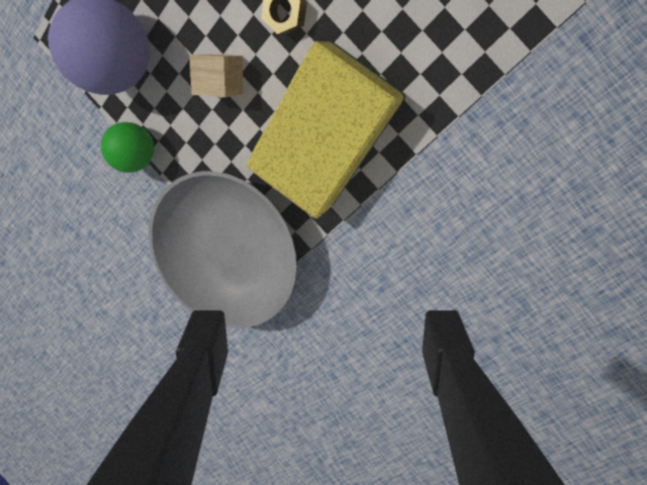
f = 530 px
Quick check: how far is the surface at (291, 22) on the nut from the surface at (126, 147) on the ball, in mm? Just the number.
155
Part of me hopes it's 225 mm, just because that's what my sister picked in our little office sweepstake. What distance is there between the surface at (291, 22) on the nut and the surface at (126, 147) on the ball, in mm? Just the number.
155
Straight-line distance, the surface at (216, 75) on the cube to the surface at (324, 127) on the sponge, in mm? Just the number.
87
